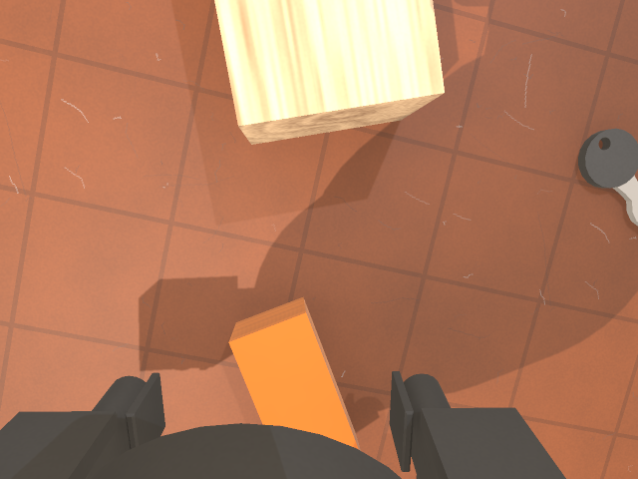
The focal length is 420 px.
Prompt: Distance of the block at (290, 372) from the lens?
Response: The camera is separated from the block at (290, 372) by 11.9 cm.

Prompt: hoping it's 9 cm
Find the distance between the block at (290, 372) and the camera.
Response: The distance between the lens and the block at (290, 372) is 11.9 cm.

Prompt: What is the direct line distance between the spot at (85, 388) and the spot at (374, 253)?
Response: A string stretched from the spot at (85, 388) to the spot at (374, 253) would measure 10 cm.

